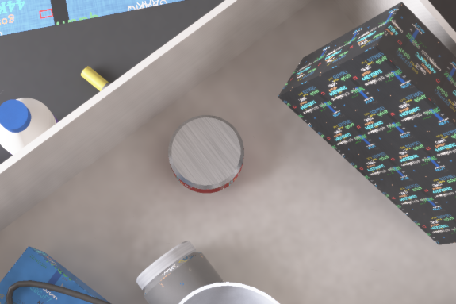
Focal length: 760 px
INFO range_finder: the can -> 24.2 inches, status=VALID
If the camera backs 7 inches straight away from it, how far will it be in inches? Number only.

31.2

